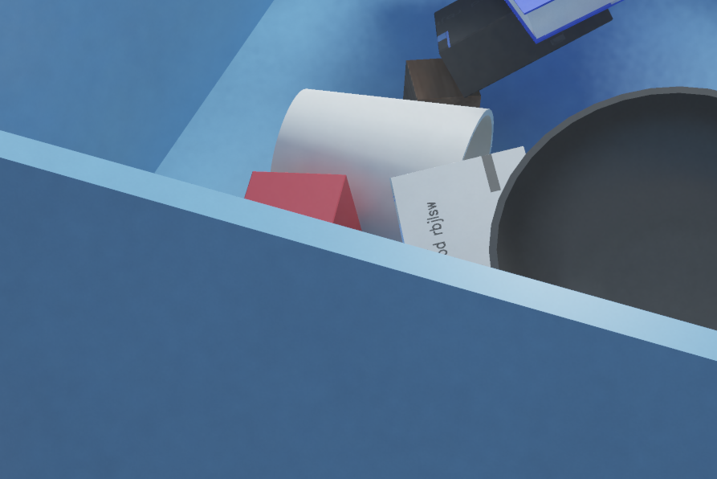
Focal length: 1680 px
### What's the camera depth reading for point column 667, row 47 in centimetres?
About 99.5 cm

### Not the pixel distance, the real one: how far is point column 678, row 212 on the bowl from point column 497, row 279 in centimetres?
About 14.1 cm

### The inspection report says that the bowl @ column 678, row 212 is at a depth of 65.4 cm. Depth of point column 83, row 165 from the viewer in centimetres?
About 57.1 cm

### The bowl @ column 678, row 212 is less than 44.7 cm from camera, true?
Nope

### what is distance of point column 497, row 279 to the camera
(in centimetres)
About 54 cm

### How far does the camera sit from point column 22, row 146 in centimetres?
About 57.7 cm

